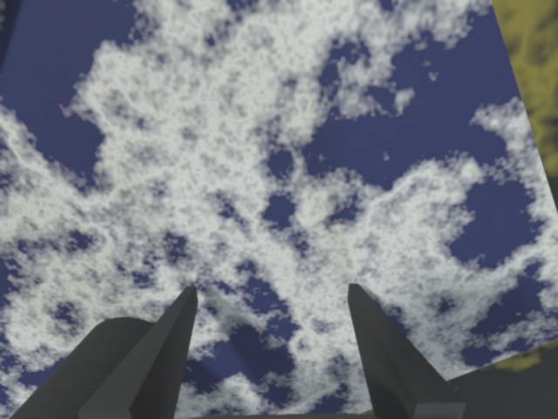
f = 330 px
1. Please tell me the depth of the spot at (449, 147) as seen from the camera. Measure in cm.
Depth: 12 cm.
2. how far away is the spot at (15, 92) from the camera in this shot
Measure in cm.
The camera is 12 cm from the spot at (15, 92).
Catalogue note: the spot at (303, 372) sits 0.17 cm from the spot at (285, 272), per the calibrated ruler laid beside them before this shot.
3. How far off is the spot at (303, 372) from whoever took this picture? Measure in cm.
The depth is 17 cm.
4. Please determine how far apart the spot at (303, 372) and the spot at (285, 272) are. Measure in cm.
0.17 cm can't be right. It looks like about 6 cm.
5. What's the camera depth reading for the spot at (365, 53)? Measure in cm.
Around 11 cm.
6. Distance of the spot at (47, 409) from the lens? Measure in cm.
About 11 cm.
